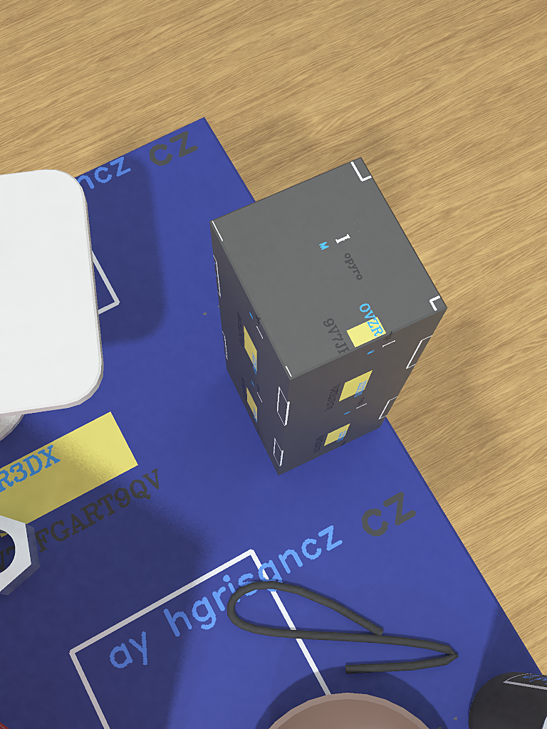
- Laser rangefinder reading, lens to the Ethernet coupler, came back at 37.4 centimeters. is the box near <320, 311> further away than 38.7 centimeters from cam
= No
